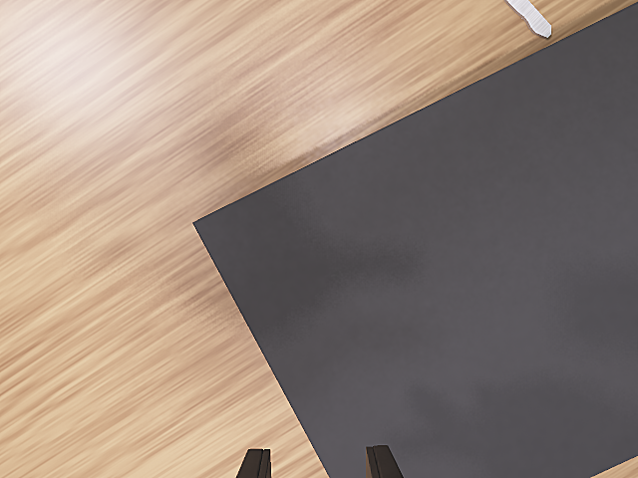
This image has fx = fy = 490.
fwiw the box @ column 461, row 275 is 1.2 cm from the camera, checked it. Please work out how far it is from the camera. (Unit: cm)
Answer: 1.2 cm can't be right. It looks like about 23.9 cm.
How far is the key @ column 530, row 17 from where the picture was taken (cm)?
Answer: ~24.6 cm
